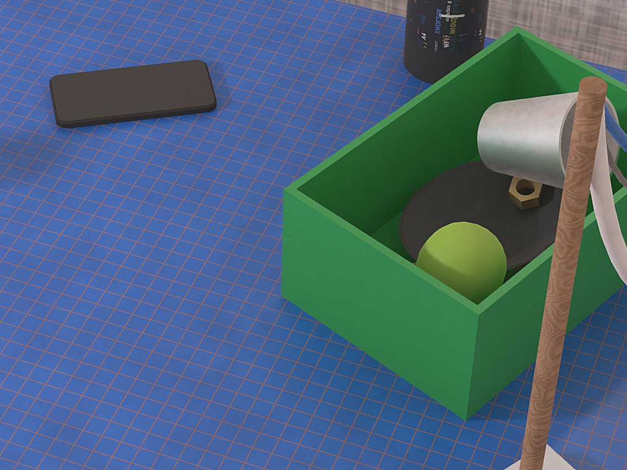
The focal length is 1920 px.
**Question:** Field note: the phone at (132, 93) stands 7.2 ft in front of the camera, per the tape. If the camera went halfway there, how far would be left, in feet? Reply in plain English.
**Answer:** It works out to 3.6 ft.

